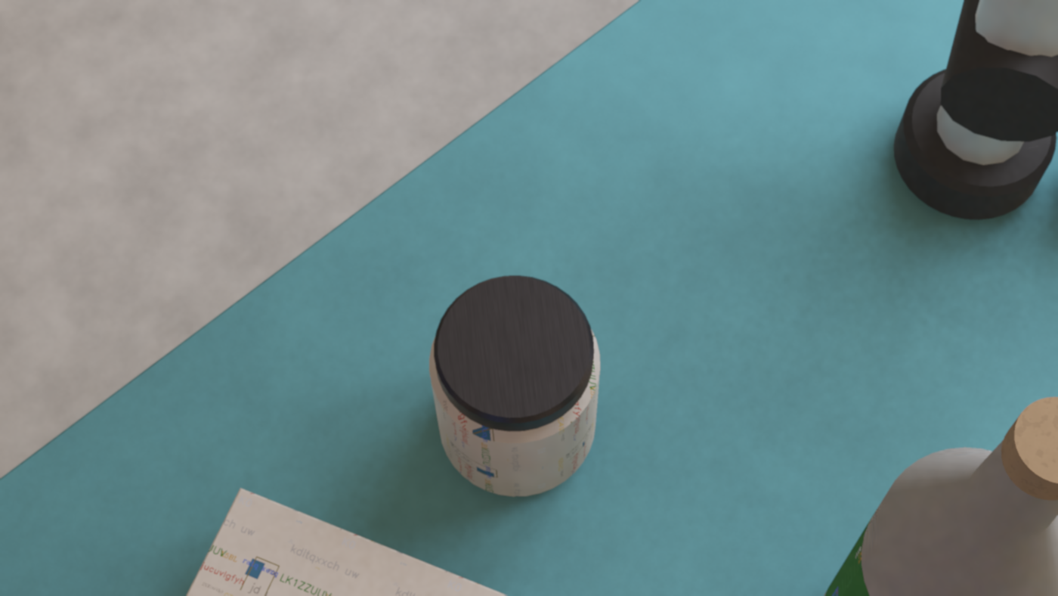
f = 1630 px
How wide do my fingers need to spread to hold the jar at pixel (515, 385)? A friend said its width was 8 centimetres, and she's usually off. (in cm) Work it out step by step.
Depth ≈ 76.6 cm
Edge pixels: (431, 385), (598, 385)
Size in the image = 598 − 431 = 167 px
Physical size = depth × size in the image / focal length = 76.6 × 167 / 1630 = 7.8 cm
